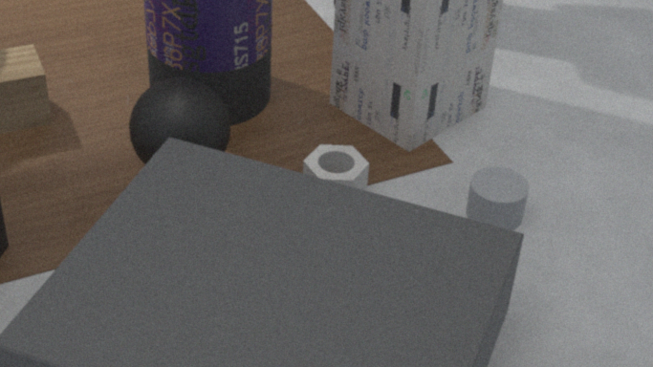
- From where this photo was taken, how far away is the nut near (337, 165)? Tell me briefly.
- Relative to the camera, the nut near (337, 165) sits at a depth of 25 inches.
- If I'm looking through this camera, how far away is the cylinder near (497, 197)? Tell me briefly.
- The cylinder near (497, 197) has a depth from the camera of 23.5 inches.
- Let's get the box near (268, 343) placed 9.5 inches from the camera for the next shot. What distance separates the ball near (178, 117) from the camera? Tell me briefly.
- Along the camera's viewing axis, the ball near (178, 117) is 23.3 inches out.
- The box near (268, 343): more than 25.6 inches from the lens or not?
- no
